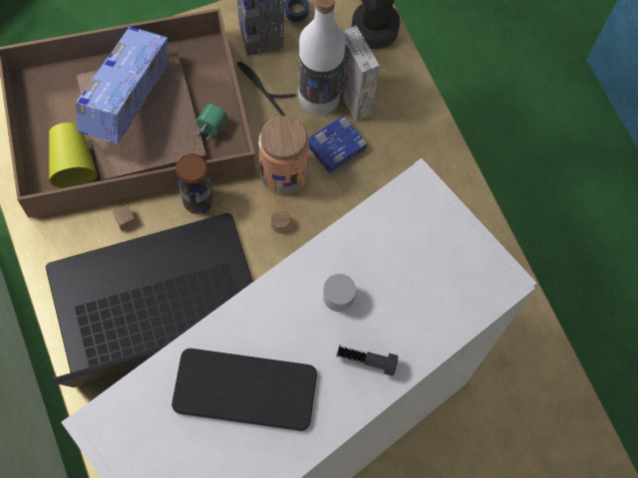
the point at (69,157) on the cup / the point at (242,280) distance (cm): 35.6
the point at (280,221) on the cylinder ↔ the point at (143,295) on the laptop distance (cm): 26.2
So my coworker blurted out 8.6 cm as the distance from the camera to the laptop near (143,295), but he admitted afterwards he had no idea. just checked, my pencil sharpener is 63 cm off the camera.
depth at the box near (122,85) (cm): 166.6
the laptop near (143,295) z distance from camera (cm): 166.3
